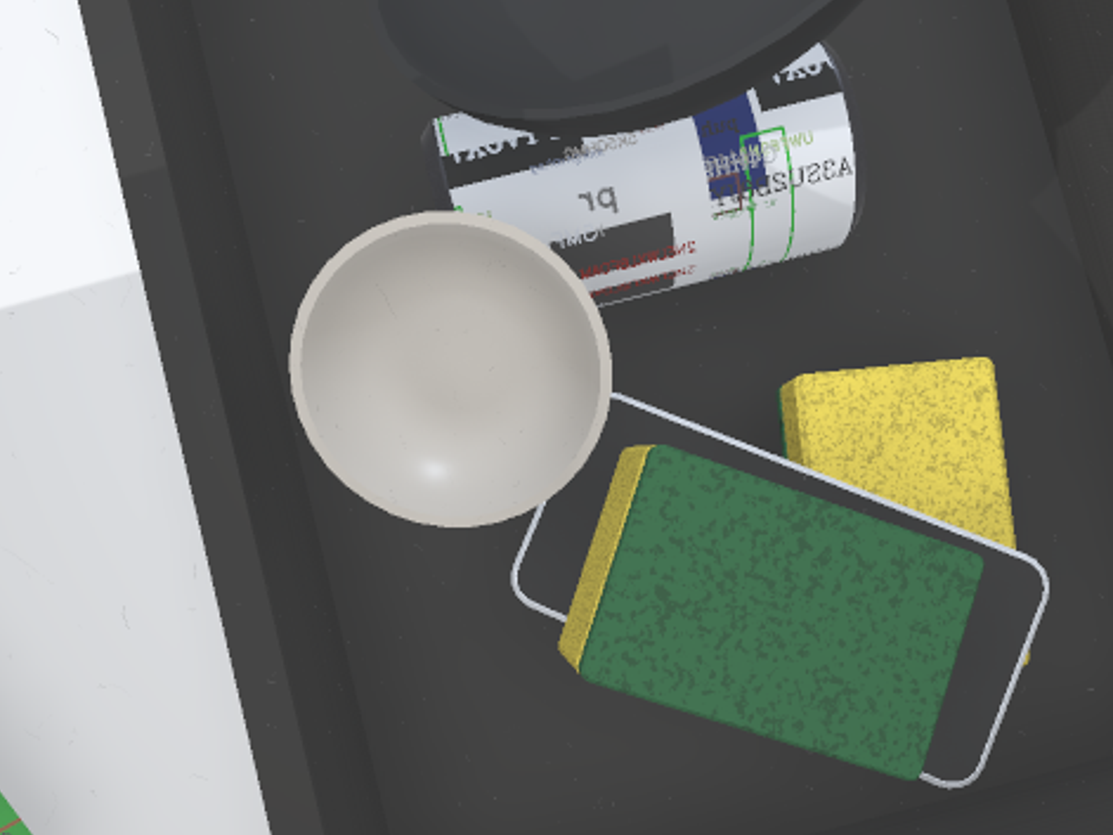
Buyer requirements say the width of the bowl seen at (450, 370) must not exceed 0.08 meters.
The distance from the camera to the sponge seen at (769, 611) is 0.26 meters.
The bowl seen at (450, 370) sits 0.29 meters from the camera.
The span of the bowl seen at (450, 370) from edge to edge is 0.09 meters.
